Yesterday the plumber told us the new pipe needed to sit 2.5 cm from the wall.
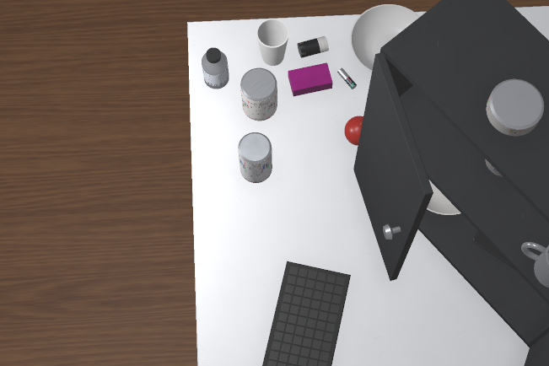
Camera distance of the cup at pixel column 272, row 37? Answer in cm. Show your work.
Physical size ≈ 6.1 cm
Opposite edges: (258, 42), (287, 42)
Apparent size = 287 - 258 = 29 px
Focal length ≈ 1030 px
Distance from the camera = focal length · physical size / apparent size = 1030 · 6.1 / 29 = 216.7 cm
